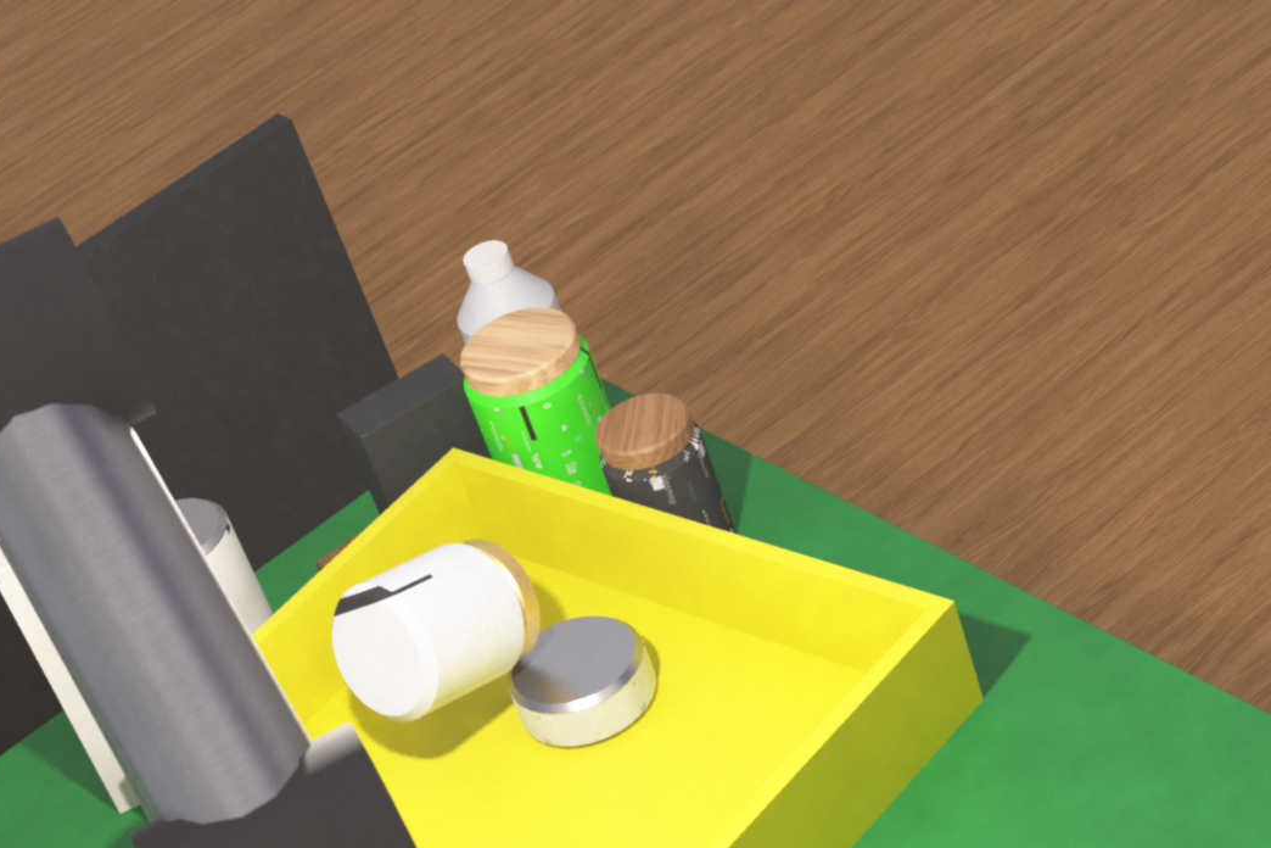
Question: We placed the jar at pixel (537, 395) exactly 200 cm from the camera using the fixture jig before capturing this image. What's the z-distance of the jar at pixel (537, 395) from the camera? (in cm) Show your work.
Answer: Depth = 200.0 cm (from the question)
There's nothing to calculate: the depth is 200.0 cm.
